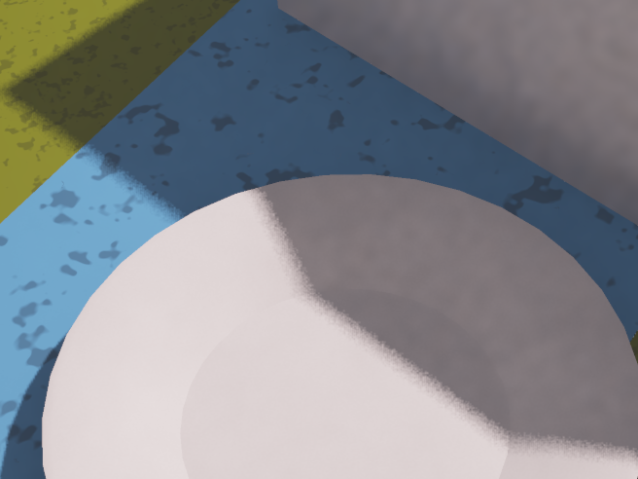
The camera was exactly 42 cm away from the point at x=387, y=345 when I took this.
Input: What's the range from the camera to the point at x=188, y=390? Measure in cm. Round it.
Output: 41 cm
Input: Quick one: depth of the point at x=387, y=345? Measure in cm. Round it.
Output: 42 cm
